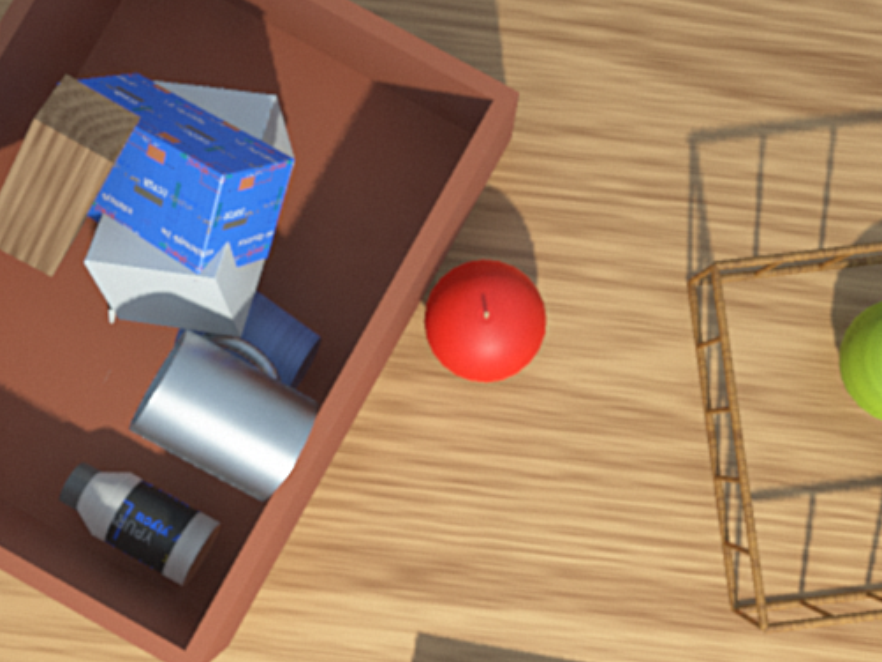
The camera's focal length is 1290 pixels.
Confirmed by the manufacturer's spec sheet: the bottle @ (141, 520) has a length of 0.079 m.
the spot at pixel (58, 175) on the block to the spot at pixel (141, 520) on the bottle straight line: 0.178 m
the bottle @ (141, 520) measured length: 0.079 m
